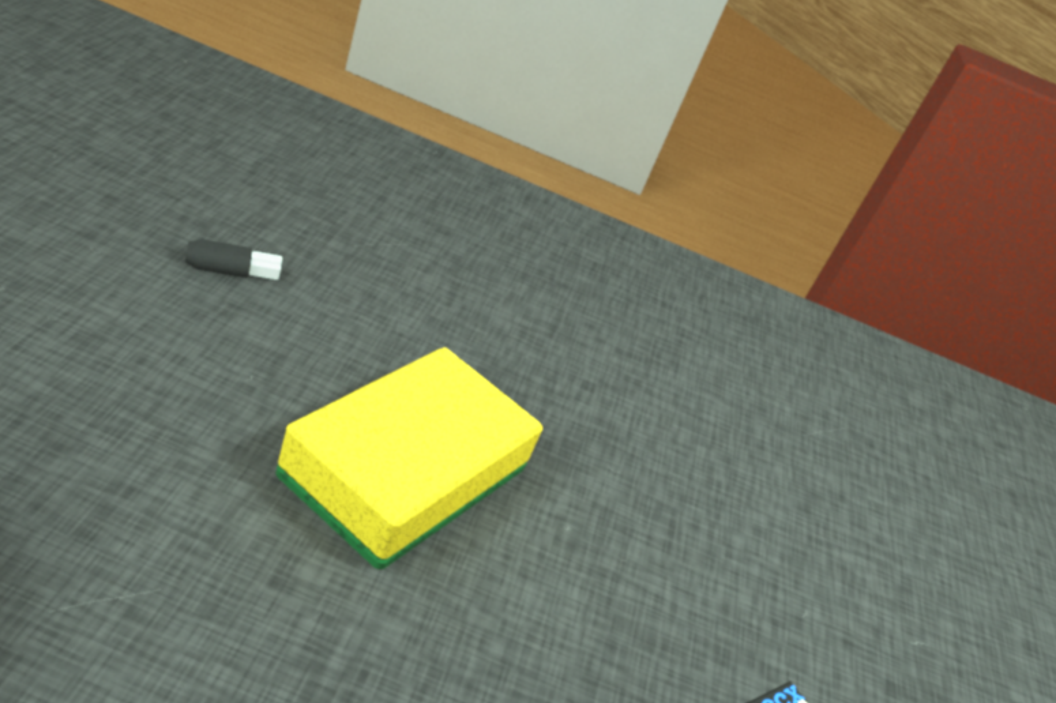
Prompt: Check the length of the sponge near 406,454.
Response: 9.9 cm

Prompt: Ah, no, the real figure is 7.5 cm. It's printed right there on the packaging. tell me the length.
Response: 7.5 cm

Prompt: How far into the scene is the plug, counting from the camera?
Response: 38.5 cm

